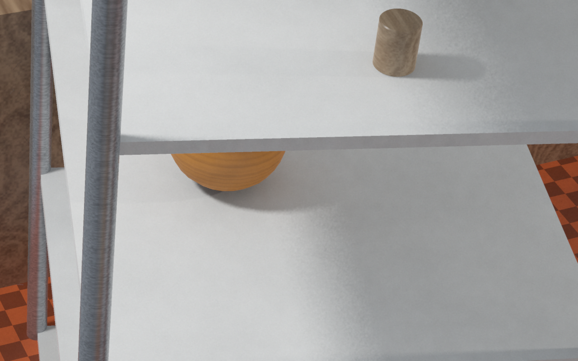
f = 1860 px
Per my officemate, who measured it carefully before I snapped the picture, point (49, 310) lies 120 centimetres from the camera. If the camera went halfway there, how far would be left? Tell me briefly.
That comes to 60 centimetres.
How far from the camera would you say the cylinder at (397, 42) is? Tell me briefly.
That's 75 centimetres.
